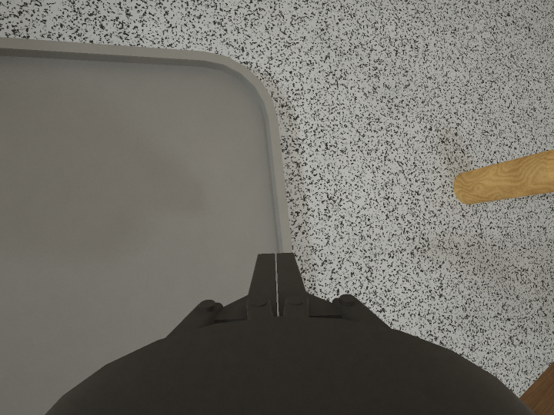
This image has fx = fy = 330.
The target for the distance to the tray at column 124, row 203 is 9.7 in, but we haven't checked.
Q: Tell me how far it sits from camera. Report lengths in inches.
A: 8.2 in
